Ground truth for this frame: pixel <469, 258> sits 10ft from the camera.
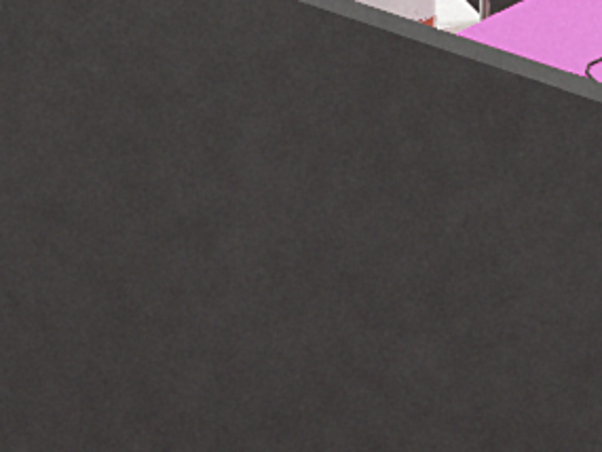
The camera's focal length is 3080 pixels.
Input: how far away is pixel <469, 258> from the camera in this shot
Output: 10ft.
